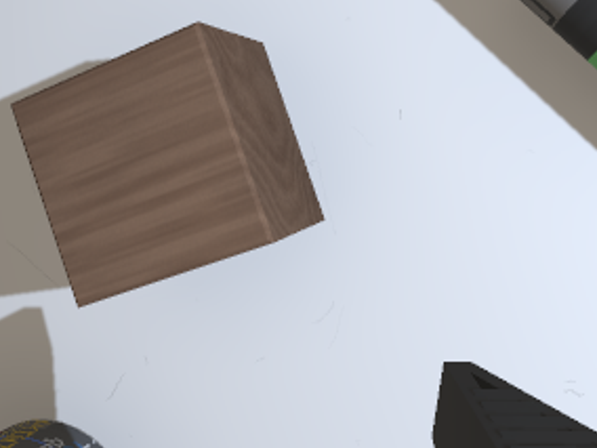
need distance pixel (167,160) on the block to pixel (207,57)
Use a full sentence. The segment joining pixel (167,160) on the block and pixel (207,57) has a length of 28 mm.
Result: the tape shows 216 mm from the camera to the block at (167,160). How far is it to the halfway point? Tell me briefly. It works out to 108 mm.
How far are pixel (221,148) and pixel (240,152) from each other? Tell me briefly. From pixel (221,148) to pixel (240,152) it is 5 mm.
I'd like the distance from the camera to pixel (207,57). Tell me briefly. The depth at pixel (207,57) is 211 mm.
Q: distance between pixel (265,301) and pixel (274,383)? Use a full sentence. The segment joining pixel (265,301) and pixel (274,383) has a length of 26 mm.
